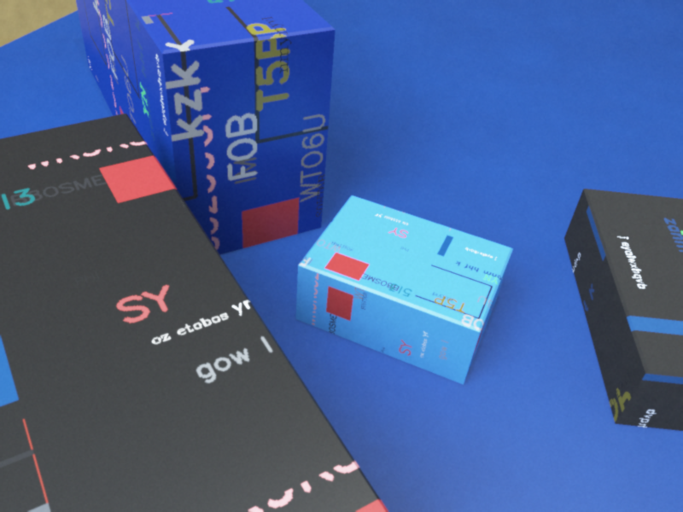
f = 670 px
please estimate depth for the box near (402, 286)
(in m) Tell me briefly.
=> It's roughly 0.22 m from the lens.
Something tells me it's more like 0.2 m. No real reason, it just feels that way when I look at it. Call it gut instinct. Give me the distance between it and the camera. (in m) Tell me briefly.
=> Its depth is about 0.22 m.
